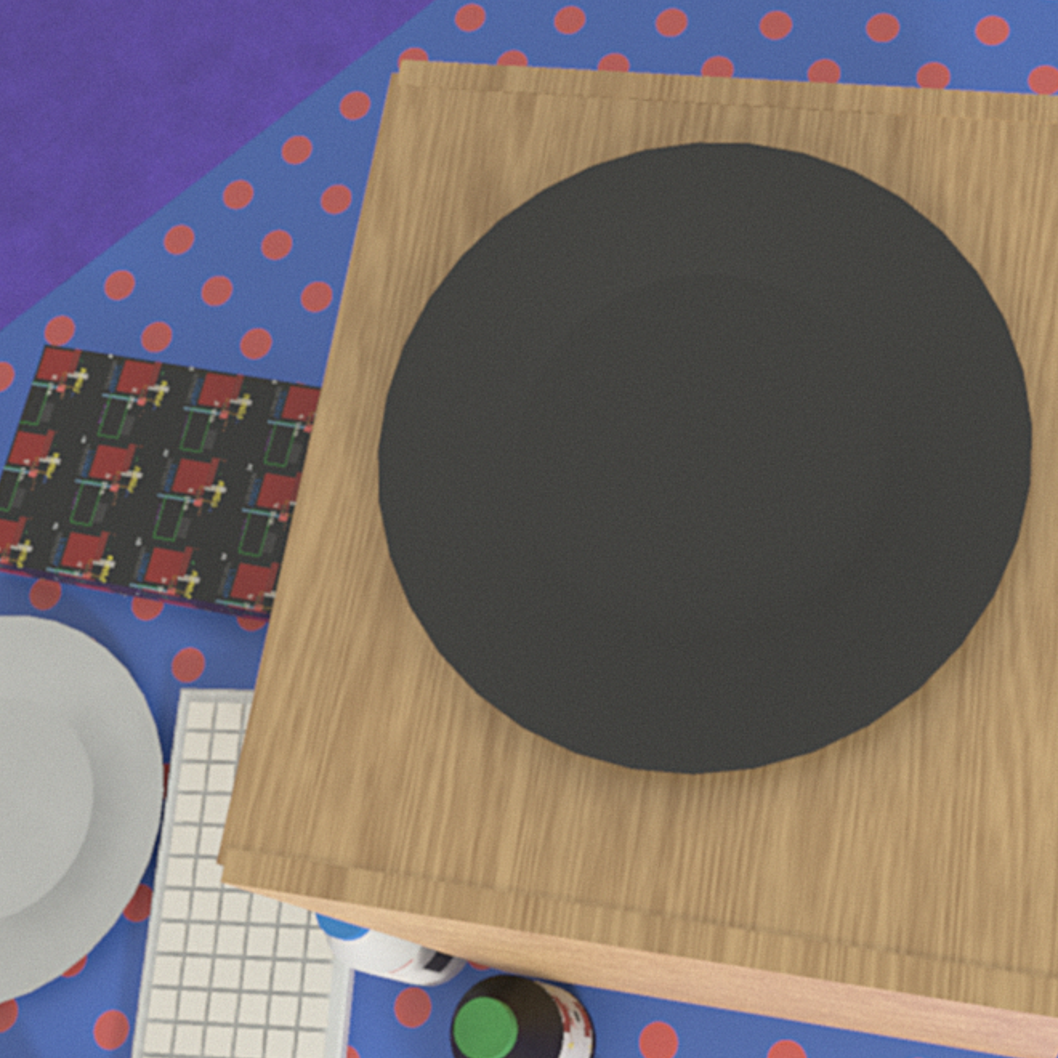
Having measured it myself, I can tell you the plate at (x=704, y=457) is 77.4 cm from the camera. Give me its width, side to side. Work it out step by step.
Depth = 77.4 cm (as stated)
Endpoints: (379, 458), (1031, 458)
Apparent span = 1031 - 379 = 652 px
Focal length: about 2010 px
True span = depth * apparent span / focal length = 77.4 * 652 / 2010 = 25.1 cm
